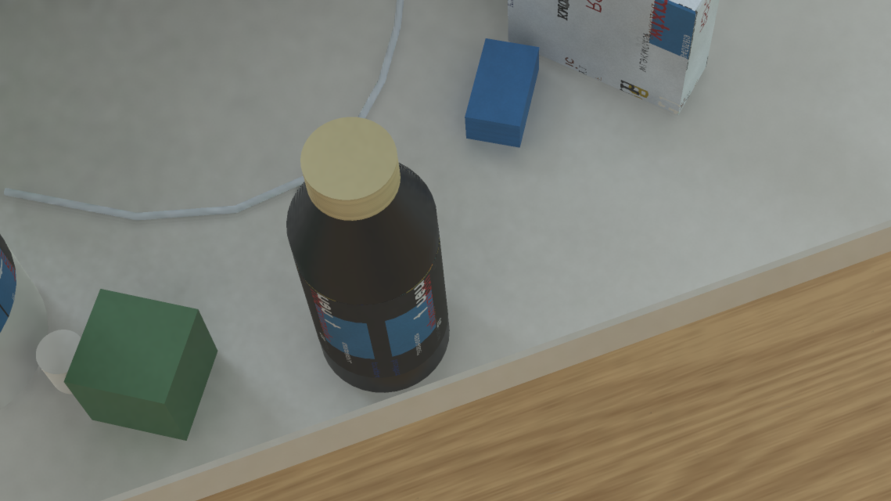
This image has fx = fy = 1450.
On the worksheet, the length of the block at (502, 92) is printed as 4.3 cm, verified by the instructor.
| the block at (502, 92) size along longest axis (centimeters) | 4.3 |
